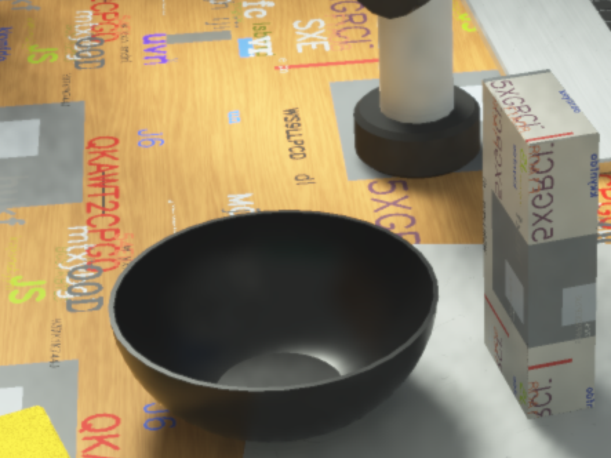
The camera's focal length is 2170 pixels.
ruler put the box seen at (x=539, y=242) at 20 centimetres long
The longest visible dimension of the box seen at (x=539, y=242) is 20 centimetres.
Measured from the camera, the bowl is 133 centimetres away.
